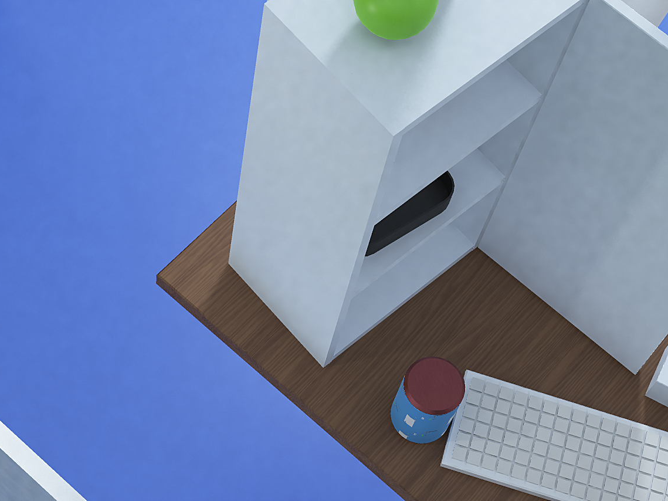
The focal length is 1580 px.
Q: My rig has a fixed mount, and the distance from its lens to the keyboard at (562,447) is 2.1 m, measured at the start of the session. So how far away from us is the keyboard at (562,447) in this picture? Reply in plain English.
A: The range from the camera to the keyboard at (562,447) is 2.1 m.
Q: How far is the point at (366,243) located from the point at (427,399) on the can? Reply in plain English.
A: As the crow flies, the point at (427,399) on the can to the point at (366,243) is 0.29 m.
